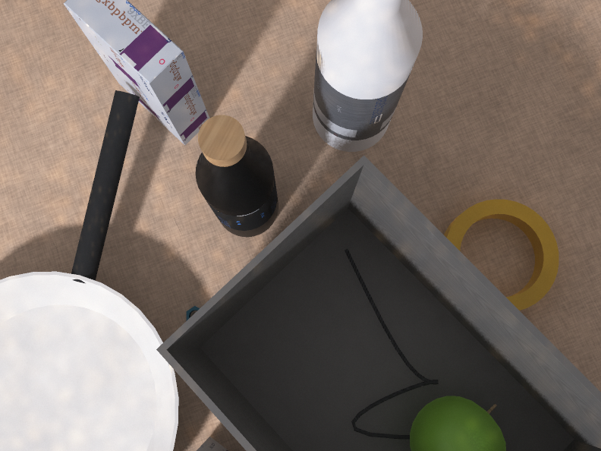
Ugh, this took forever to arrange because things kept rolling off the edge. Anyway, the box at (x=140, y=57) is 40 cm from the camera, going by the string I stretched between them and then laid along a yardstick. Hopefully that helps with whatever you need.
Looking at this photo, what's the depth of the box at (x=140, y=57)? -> 40 cm
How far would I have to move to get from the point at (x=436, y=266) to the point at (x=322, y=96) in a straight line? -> About 13 cm
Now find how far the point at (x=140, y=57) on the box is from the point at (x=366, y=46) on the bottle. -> About 13 cm
